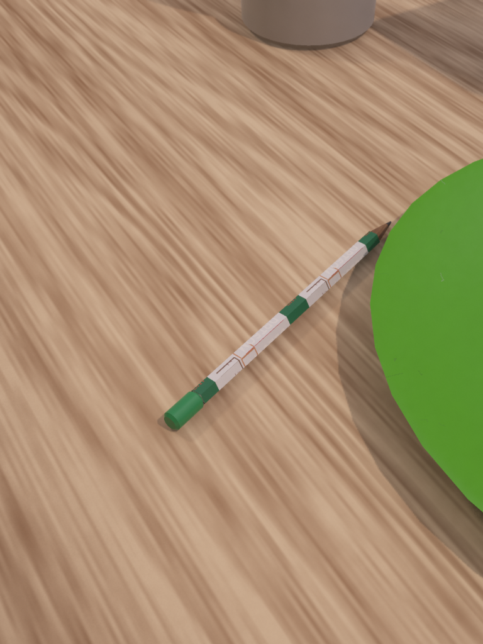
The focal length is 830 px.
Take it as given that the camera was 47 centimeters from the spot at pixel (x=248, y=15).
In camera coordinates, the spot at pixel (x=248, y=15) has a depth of 47 centimeters.
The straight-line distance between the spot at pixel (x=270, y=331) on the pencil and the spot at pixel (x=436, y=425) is 7 centimeters.
